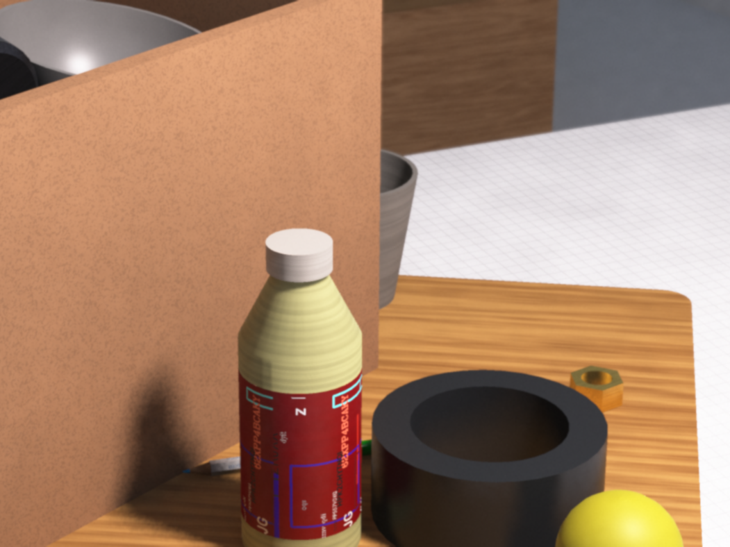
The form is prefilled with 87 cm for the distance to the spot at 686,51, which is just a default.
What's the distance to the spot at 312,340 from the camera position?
92.3 cm

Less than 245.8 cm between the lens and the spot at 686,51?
no

